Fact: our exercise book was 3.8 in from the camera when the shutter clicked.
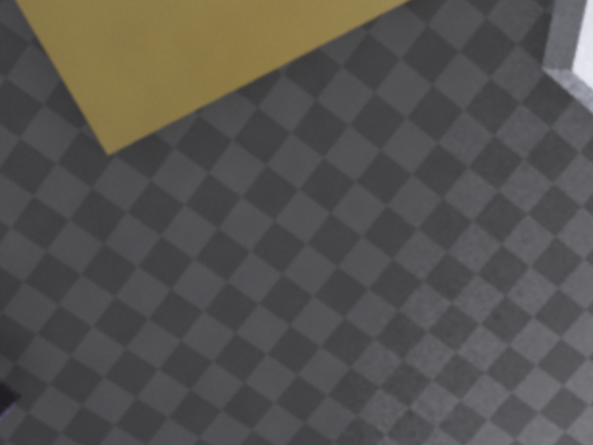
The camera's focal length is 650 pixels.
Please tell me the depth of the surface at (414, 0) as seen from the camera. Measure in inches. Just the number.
6.6

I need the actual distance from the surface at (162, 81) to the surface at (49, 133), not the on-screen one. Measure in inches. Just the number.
1.4

